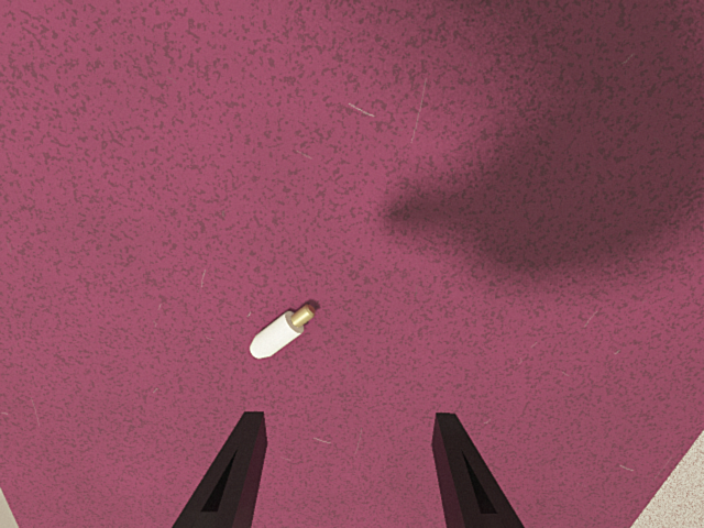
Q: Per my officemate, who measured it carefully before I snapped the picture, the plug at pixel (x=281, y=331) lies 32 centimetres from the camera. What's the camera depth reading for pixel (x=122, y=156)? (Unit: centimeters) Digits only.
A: 27.7
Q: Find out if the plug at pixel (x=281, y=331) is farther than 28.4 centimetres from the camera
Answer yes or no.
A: Yes.
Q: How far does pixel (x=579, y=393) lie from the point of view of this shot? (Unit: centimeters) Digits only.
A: 37.2
